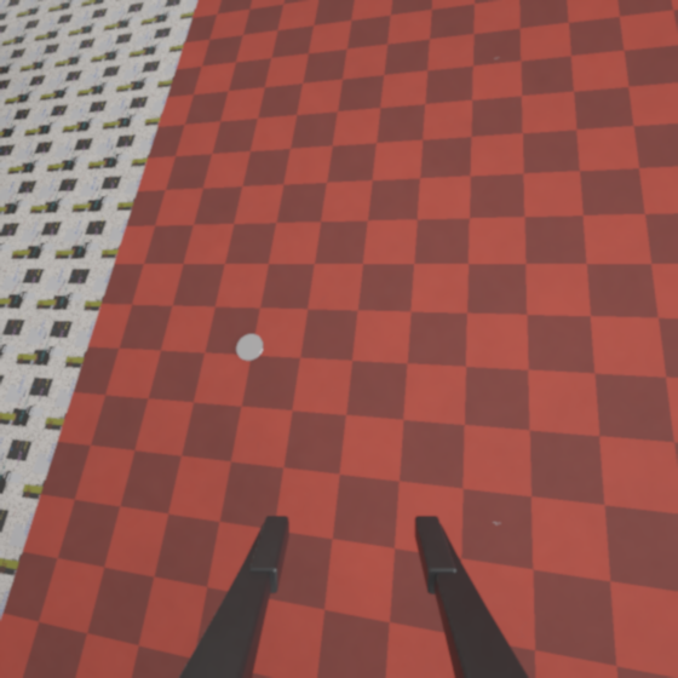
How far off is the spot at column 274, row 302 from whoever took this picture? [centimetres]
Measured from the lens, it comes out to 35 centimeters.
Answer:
35
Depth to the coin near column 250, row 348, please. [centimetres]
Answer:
33.8
